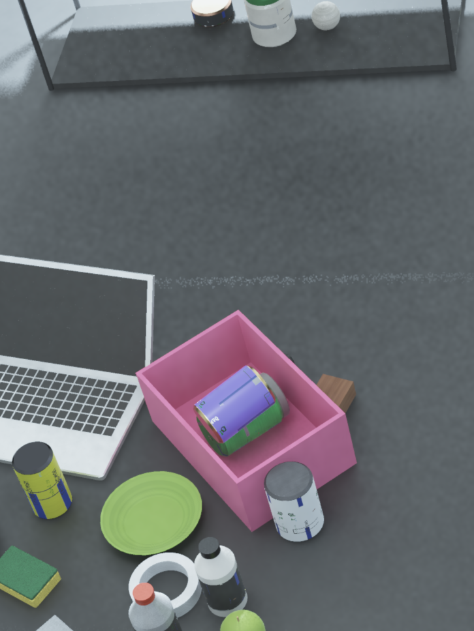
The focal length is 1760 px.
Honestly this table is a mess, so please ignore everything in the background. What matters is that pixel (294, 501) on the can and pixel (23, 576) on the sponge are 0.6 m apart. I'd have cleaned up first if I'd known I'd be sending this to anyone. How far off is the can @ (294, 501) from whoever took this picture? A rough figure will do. 3.5 m
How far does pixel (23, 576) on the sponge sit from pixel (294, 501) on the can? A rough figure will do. 0.6 m
